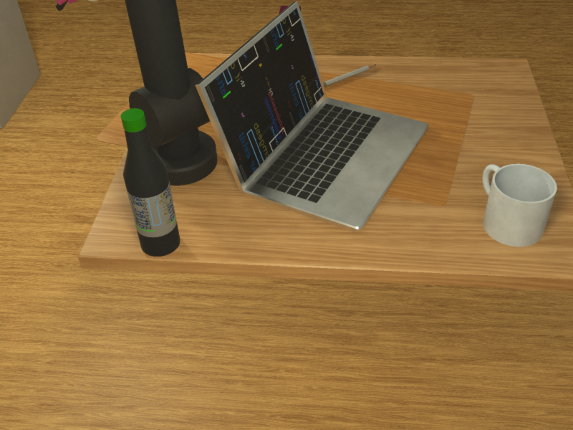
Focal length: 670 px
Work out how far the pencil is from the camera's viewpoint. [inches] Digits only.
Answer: 53.2
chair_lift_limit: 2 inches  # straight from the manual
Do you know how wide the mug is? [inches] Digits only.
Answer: 3.5
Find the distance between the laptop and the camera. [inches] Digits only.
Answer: 47.4
